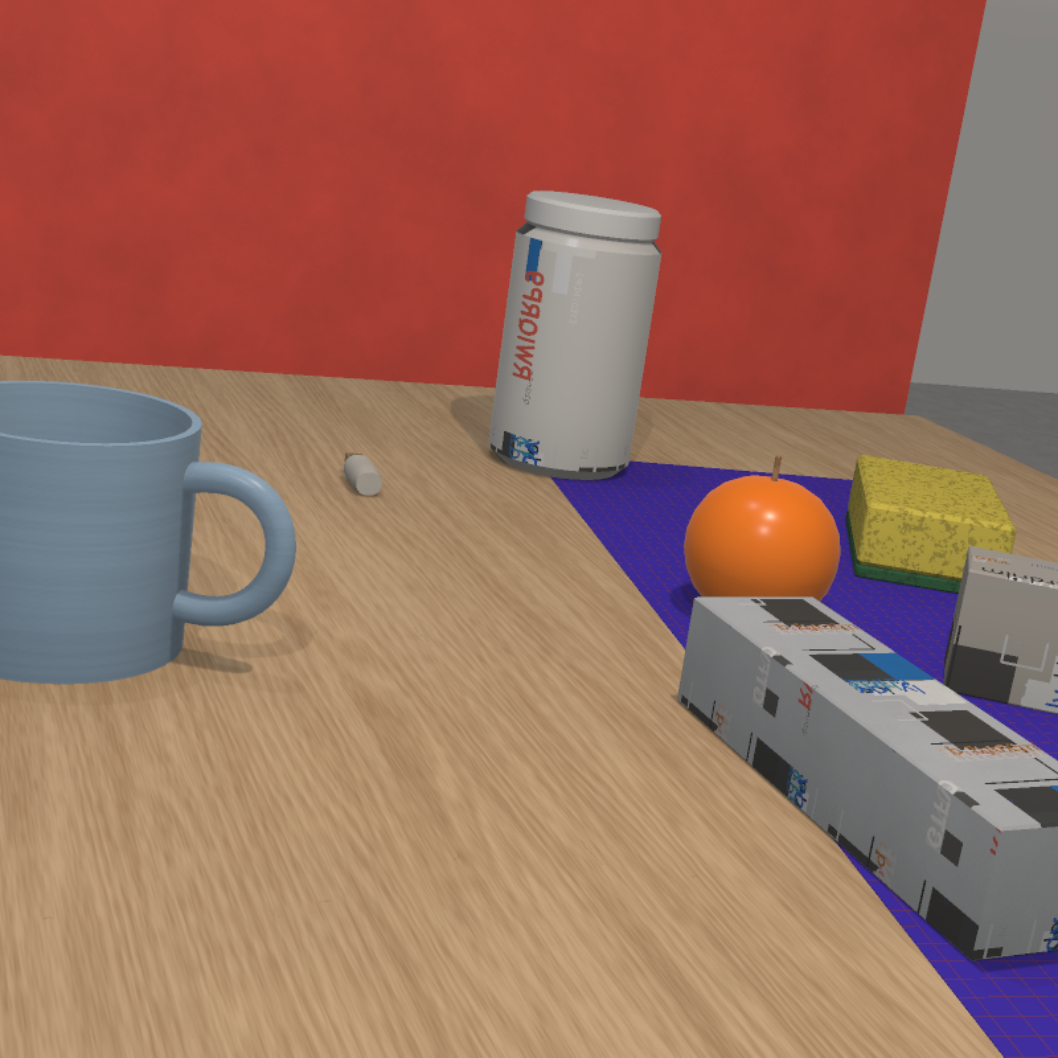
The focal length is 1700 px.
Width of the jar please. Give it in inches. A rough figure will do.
around 3 inches
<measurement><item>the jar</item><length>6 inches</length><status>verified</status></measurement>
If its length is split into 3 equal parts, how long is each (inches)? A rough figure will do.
2 inches
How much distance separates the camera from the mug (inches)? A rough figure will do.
around 22 inches
